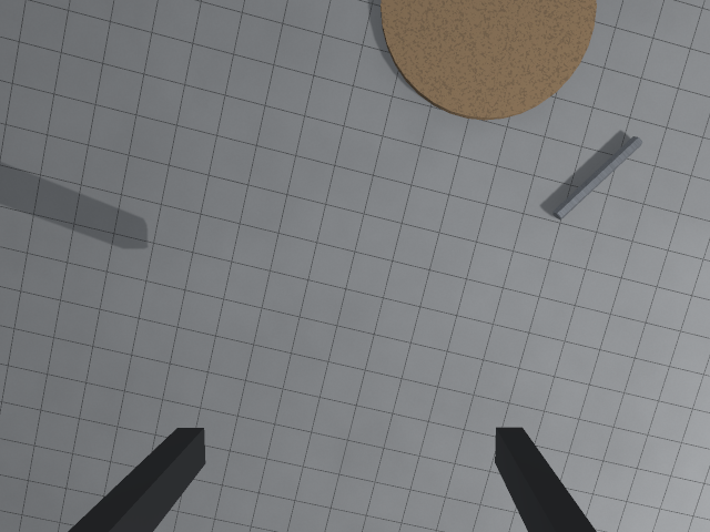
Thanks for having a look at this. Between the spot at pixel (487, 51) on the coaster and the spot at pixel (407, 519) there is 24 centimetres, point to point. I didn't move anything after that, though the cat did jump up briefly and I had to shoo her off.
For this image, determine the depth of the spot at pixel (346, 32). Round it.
It's 19 centimetres away.
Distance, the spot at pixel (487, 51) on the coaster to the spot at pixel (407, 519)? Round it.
From what you told me, 24 centimetres.
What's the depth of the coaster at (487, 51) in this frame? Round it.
The camera is 19 centimetres from the coaster at (487, 51).
